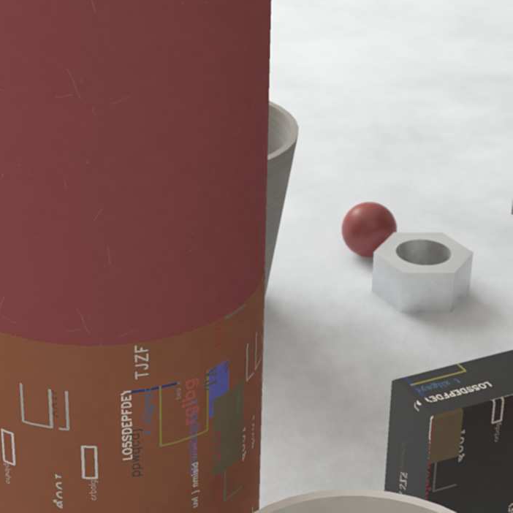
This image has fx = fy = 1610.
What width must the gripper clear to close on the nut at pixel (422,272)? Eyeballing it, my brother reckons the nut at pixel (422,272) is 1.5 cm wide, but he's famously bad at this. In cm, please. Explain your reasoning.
Depth ≈ 72.1 cm
Opposite edges: (373, 272), (470, 272)
Size in pixels = 470 - 373 = 97 px
True size = depth * size in pixels / focal length = 72.1 * 97 / 1610 = 4.3 cm
